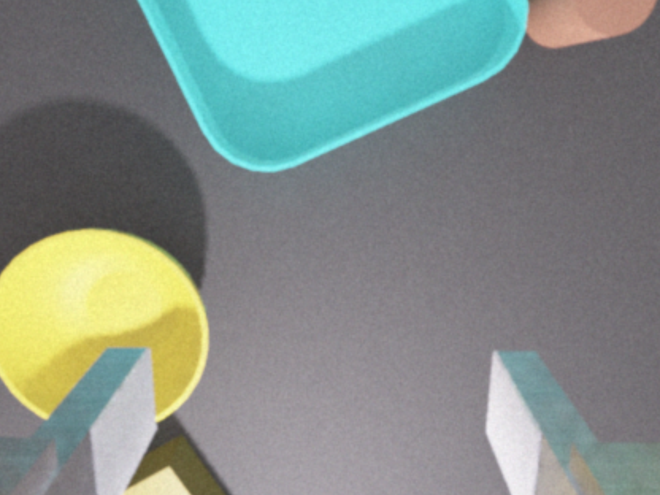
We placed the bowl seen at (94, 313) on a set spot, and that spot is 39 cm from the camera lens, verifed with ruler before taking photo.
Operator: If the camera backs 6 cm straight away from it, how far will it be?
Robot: 45 cm
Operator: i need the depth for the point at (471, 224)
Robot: About 38.5 cm
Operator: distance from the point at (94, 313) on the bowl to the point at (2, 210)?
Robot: About 8.2 cm
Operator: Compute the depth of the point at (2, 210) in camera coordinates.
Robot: About 37.7 cm
